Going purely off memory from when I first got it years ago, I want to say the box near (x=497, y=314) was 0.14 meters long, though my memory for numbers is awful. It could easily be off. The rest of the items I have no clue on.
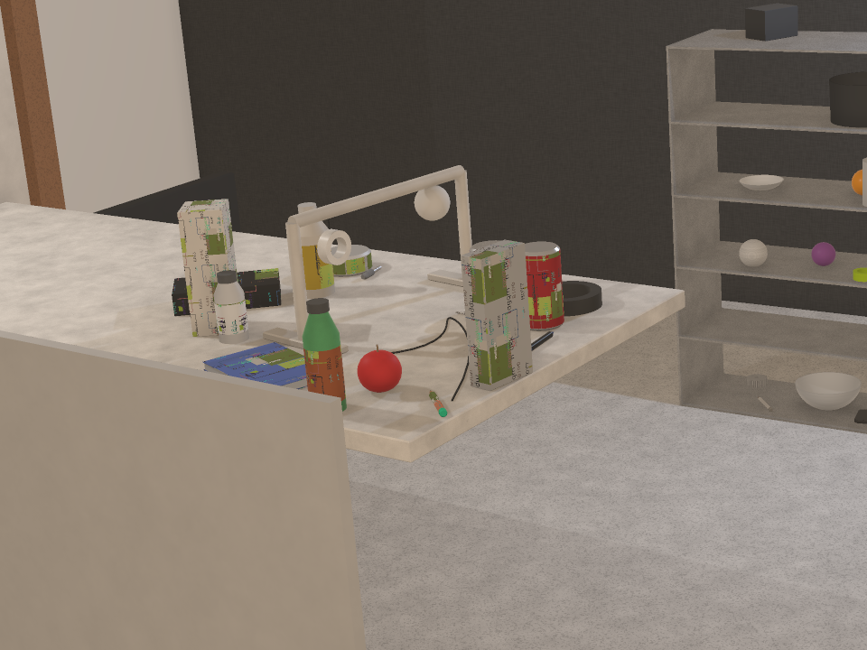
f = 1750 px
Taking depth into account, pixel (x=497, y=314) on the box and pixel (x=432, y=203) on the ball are 0.43 meters apart.
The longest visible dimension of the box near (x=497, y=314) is 0.19 meters.
